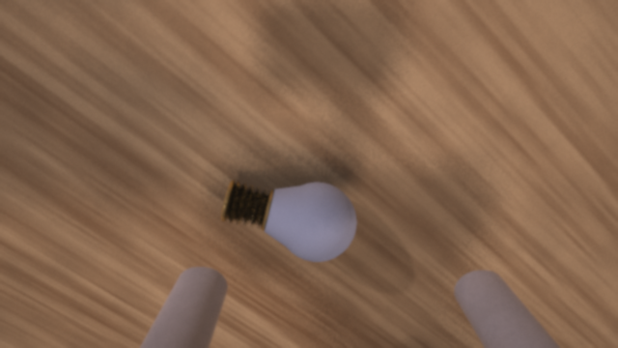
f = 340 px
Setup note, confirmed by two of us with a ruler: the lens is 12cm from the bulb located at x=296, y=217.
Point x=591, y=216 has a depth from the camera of 15cm.
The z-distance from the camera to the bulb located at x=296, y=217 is 12cm.
